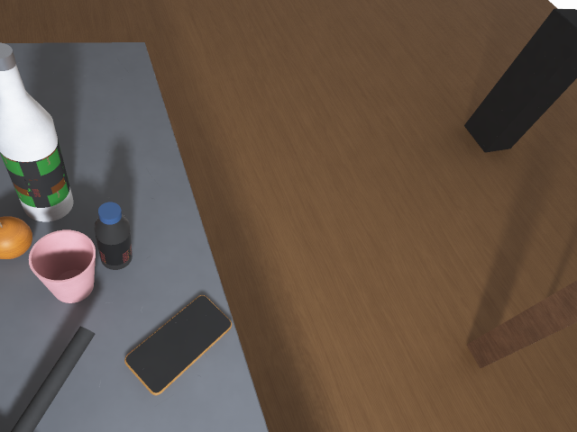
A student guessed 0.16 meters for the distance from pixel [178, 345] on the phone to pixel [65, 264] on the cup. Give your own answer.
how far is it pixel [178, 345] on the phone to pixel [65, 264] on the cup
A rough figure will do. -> about 0.21 meters
